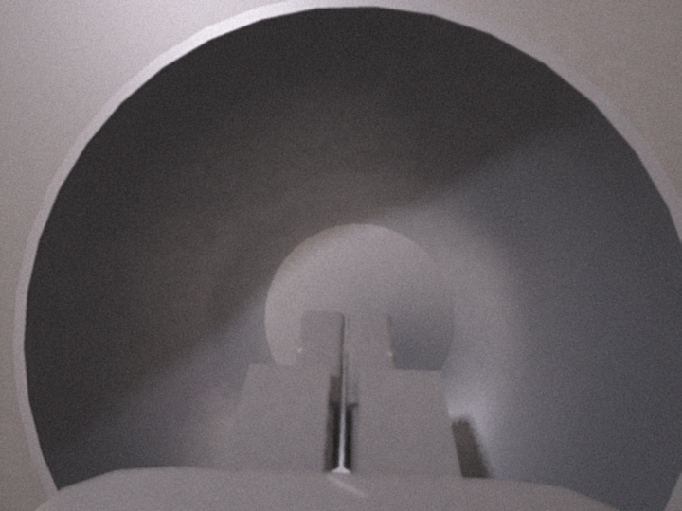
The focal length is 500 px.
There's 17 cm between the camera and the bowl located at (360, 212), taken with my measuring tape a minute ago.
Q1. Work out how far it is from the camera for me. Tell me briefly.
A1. The camera is 17 cm from the bowl located at (360, 212).

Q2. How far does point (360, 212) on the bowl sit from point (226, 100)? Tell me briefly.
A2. It comes to 5.6 cm.

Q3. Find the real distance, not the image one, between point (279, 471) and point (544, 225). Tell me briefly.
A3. I get 11.1 cm.

